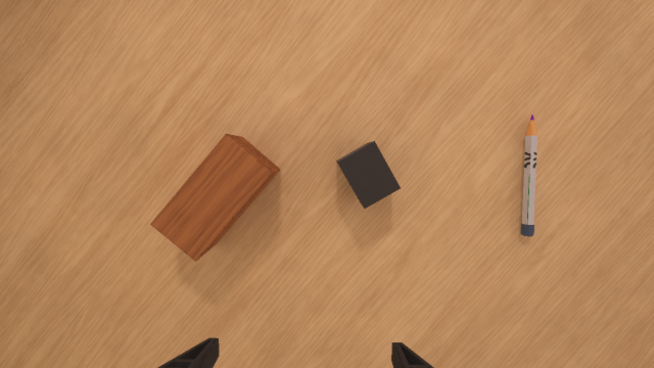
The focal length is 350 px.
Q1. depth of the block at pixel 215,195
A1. roughly 26cm

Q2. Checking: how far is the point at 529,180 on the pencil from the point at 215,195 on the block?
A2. roughly 26.5cm

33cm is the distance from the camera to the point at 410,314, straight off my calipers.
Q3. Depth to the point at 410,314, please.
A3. 33cm

